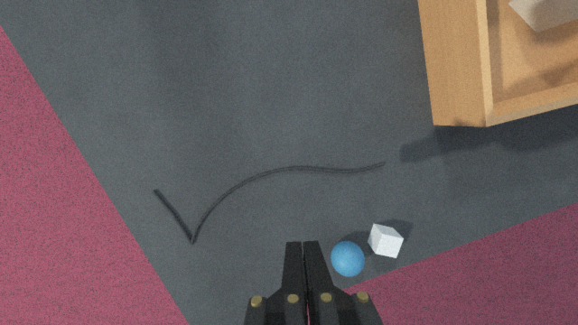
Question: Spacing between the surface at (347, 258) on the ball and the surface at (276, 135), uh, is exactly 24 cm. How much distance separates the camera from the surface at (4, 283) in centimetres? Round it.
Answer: 138

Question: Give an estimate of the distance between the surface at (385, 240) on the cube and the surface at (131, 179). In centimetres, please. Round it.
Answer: 46

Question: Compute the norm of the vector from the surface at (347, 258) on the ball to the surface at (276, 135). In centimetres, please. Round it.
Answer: 24

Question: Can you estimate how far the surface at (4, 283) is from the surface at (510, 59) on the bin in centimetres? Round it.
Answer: 260

